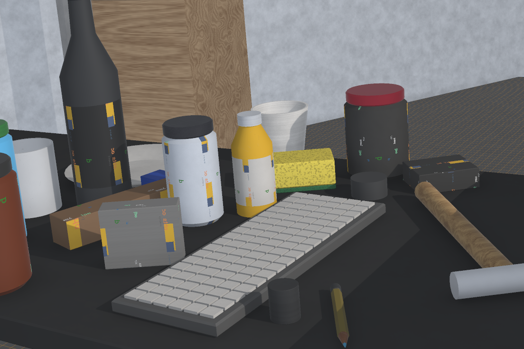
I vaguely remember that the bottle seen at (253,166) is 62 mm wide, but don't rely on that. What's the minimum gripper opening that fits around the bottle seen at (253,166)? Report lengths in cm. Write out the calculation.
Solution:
Depth ≈ 116.1 cm
Opposite edges: (232, 165), (273, 162)
Size in the image = √((273 - 232)² + (165 - 162)²) = 41 px
Focal length ≈ 930 px
Physical size = depth × size in the image / focal length = 116.1 × 41 / 930 = 5.1 cm
